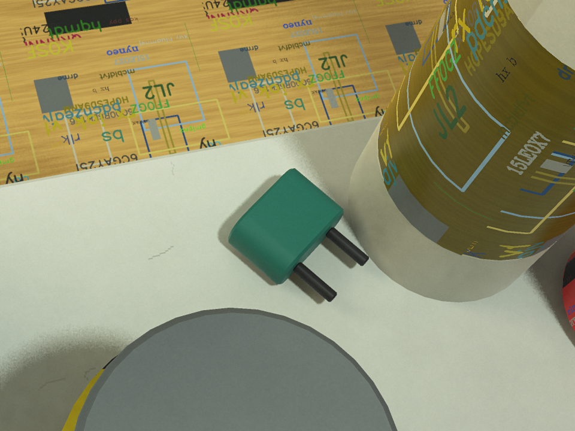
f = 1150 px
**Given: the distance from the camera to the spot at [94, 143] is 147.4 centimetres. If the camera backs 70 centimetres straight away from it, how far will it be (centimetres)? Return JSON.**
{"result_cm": 217.4}

